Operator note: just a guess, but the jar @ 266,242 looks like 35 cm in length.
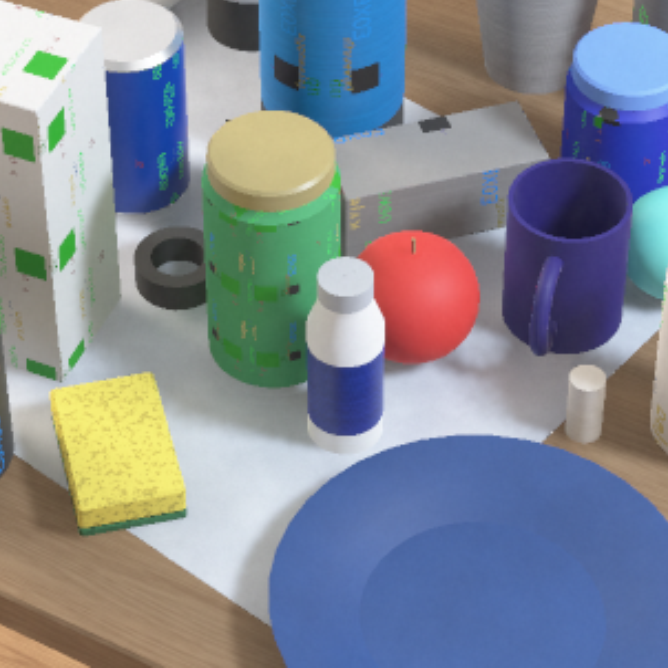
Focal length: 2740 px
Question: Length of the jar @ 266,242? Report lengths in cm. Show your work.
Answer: Depth ≈ 151.9 cm
Edge pixels: (270, 111), (270, 385)
Size in the image = 385 - 111 = 274 px
Actual size = depth × size in the image / focal length = 151.9 × 274 / 2740 = 15.2 cm
